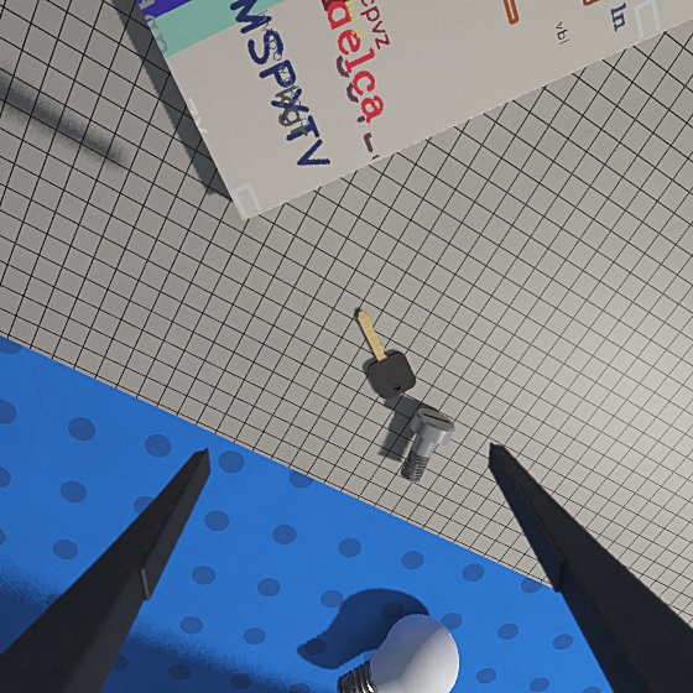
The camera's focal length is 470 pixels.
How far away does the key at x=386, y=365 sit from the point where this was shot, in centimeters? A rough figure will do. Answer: 24
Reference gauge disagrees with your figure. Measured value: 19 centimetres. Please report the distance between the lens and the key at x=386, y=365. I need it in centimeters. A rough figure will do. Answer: 19
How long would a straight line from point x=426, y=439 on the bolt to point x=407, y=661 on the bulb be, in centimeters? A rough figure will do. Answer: 10
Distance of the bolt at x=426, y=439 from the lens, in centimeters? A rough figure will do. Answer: 18
